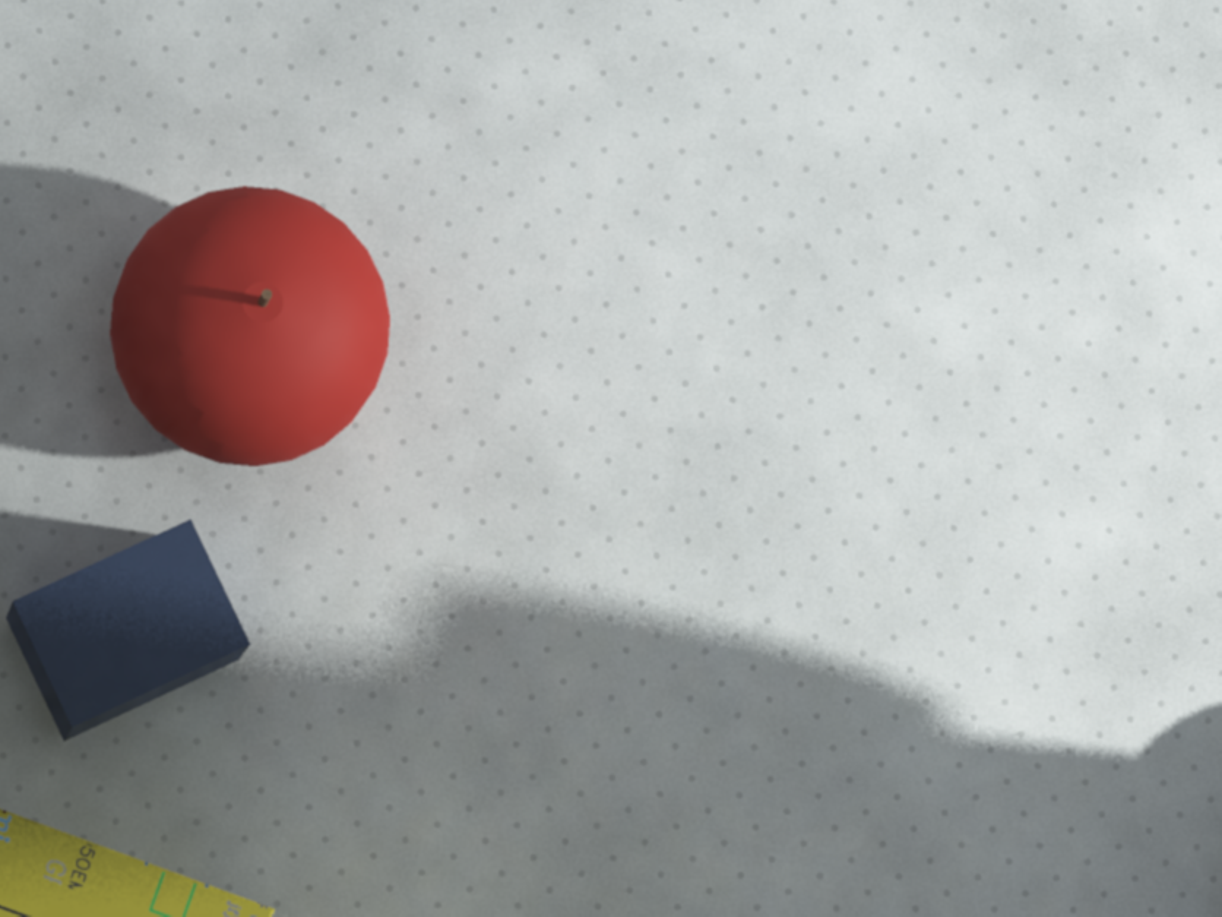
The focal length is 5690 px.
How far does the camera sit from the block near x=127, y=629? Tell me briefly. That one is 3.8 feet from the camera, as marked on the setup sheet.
The camera is 3.8 feet from the block near x=127, y=629.
